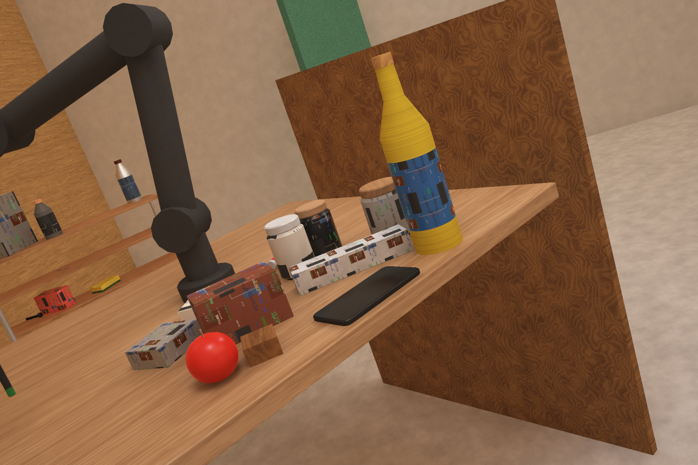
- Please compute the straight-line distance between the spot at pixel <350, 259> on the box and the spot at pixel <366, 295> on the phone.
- Around 12.6 cm
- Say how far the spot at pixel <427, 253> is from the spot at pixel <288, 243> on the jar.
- Around 23.2 cm
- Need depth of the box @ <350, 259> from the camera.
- Around 95.7 cm
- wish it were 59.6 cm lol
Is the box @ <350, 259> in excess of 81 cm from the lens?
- Yes
